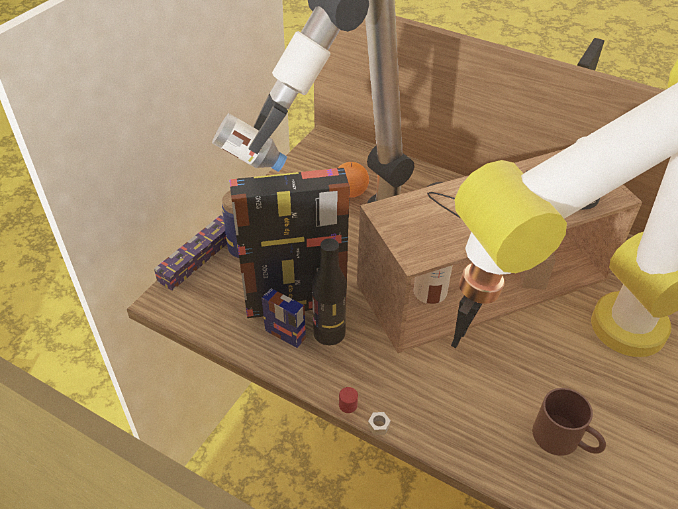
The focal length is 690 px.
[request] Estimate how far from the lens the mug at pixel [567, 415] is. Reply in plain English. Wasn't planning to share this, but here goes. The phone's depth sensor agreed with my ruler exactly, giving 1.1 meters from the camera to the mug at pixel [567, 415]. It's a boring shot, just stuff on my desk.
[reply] The z-distance from the camera to the mug at pixel [567, 415] is 1.1 meters.
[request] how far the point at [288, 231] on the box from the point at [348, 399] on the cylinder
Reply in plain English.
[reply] The Euclidean distance from the point at [288, 231] on the box to the point at [348, 399] on the cylinder measures 0.286 meters.
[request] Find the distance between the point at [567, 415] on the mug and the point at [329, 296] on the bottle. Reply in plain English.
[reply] Taking depth into account, the point at [567, 415] on the mug and the point at [329, 296] on the bottle are 0.427 meters apart.
